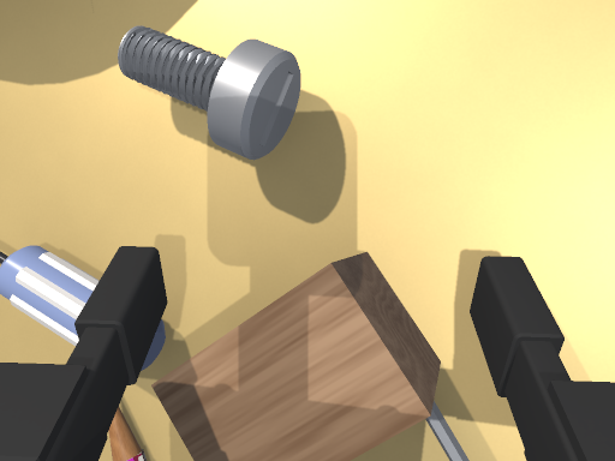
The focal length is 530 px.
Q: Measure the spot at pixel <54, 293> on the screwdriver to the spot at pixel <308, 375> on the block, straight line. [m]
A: 0.09 metres
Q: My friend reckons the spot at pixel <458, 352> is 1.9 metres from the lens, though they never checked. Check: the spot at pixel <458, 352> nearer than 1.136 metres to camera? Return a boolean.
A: True
